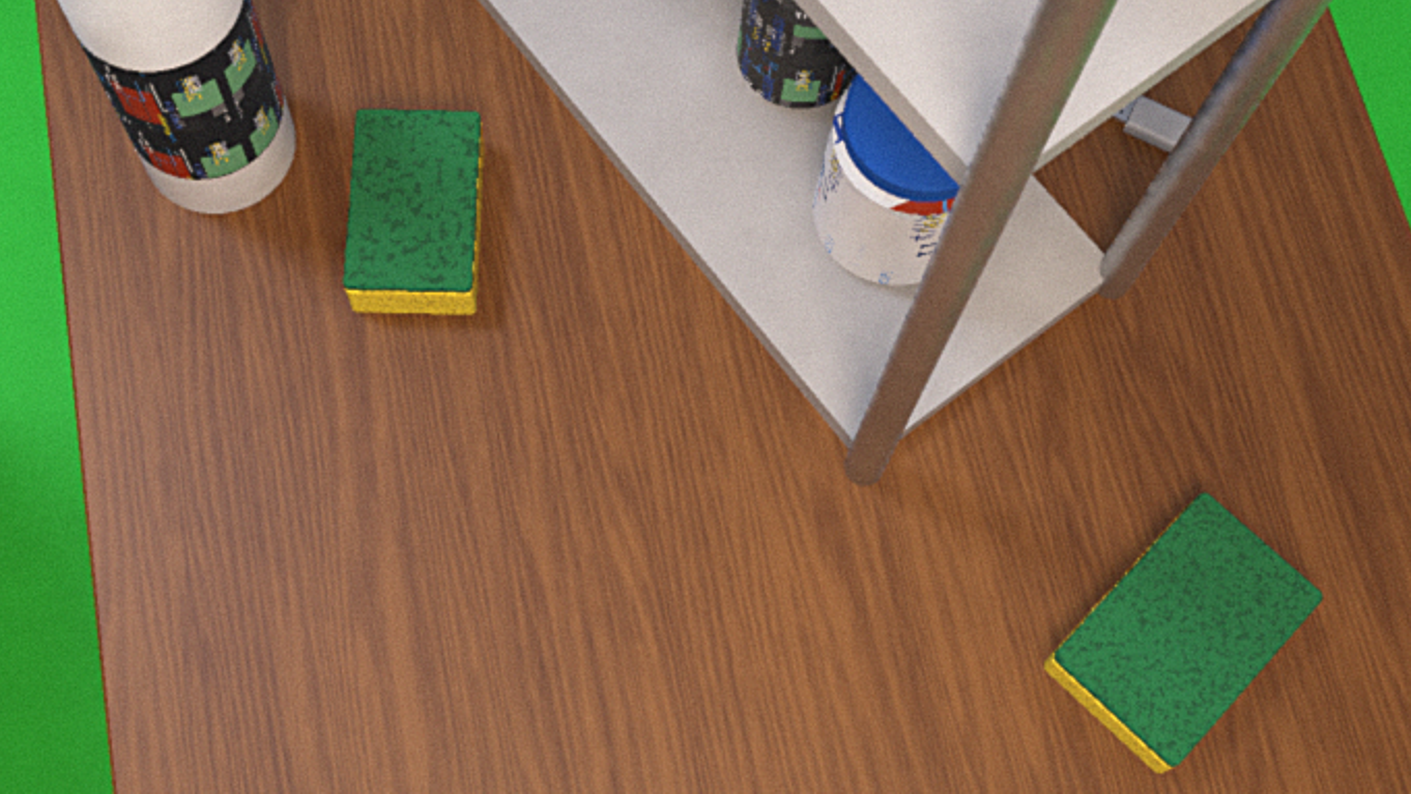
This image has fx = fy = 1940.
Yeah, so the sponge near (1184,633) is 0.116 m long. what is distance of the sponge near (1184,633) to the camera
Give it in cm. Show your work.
Actual span ≈ 11.6 cm (as stated)
Edge pixels: (1103, 721), (1265, 544)
Apparent span = sqrt((1265 - 1103)^2 + (721 - 544)^2) = 240 px
Depth = focal length * actual span / apparent span = 1940 * 11.6 / 240 = 93.8 cm
